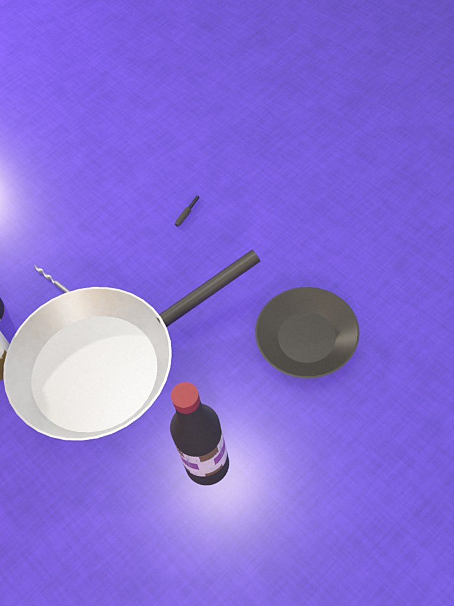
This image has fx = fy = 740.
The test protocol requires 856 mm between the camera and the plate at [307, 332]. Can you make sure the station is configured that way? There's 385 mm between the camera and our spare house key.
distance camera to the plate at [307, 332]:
1088 mm
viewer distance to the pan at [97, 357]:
1096 mm
